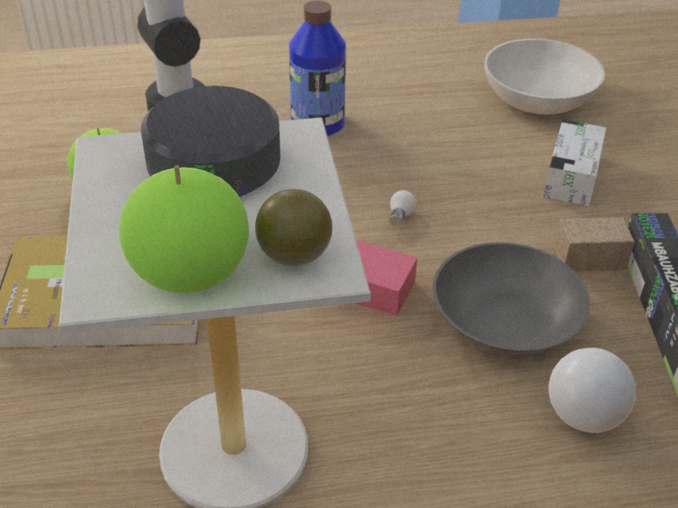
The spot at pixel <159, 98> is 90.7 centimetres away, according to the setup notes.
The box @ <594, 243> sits 74.4 centimetres from the camera.
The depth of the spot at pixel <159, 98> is 90.7 centimetres.
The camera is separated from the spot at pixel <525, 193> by 84.6 centimetres.
